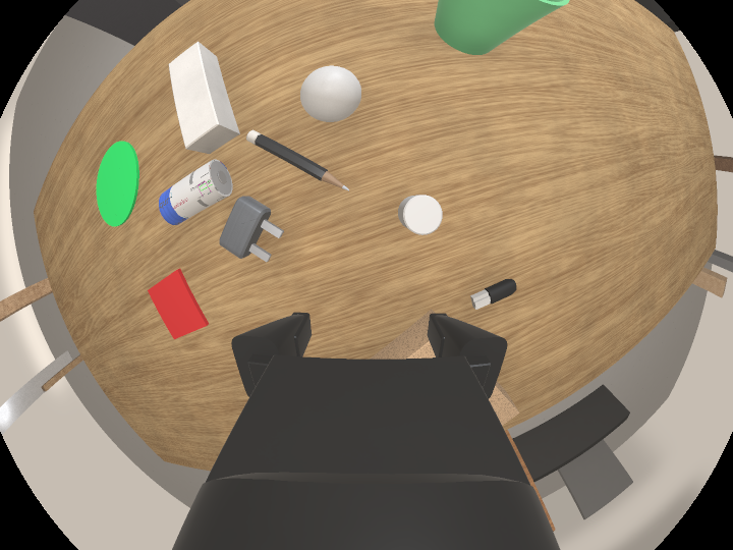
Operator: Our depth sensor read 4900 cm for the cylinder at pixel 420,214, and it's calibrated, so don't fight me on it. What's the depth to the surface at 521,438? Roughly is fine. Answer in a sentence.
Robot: I'd estimate 119 cm.
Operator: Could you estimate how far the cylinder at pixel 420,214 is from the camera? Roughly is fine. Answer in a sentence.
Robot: It looks closer to 16 cm, so I'd double-check that 4900 cm.
